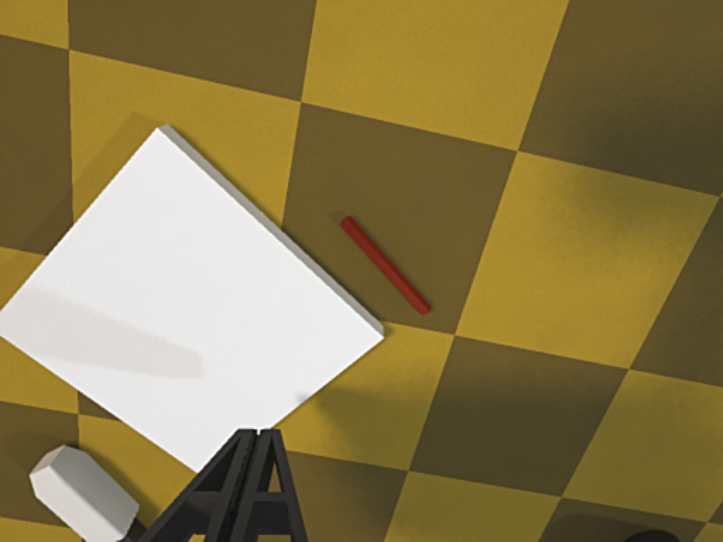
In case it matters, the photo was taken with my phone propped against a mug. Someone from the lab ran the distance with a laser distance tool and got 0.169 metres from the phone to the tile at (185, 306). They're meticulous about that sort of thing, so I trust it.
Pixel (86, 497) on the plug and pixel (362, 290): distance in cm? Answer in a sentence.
Measured in 3D, the distance from pixel (86, 497) on the plug to pixel (362, 290) is 14.1 centimeters.
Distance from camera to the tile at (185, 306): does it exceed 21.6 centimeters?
no
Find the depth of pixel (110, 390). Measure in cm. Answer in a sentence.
The camera sees pixel (110, 390) at a depth of 18.4 centimeters.
